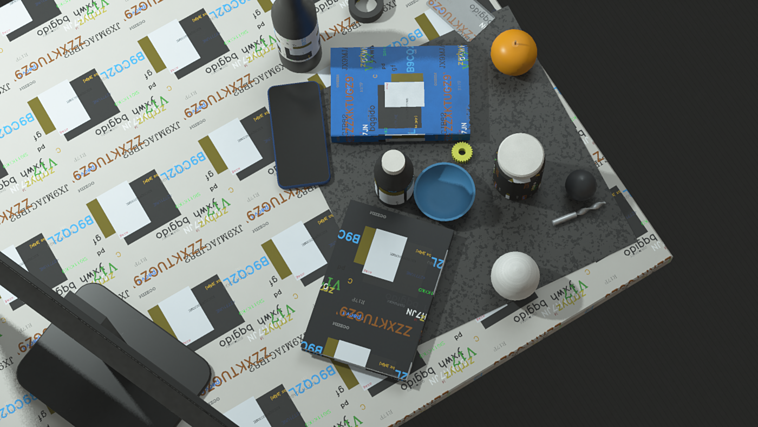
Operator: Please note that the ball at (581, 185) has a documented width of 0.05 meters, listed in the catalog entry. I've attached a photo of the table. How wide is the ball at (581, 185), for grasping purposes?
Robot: 0.05 meters
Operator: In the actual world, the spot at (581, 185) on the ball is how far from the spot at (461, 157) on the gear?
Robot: around 0.2 meters
